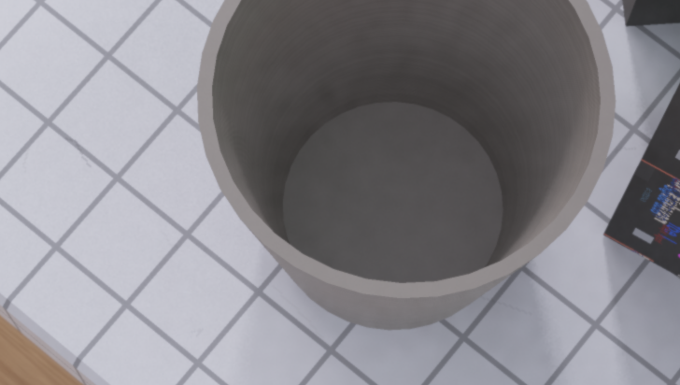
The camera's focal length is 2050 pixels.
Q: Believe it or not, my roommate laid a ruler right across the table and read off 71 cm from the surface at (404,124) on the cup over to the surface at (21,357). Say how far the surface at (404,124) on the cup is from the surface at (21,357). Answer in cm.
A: 71
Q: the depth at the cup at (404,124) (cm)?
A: 39
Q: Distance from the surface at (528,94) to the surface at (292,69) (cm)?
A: 4
